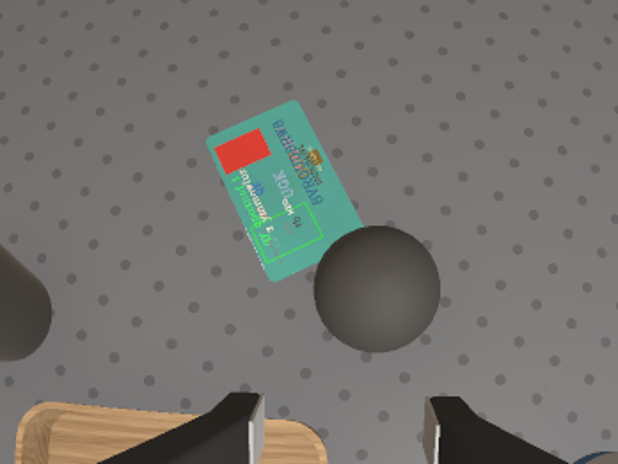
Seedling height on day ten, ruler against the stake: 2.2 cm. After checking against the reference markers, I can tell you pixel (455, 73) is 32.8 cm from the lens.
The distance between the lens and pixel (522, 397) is 28.3 cm.
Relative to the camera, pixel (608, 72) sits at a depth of 32.8 cm.
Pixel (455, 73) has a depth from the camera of 32.8 cm.
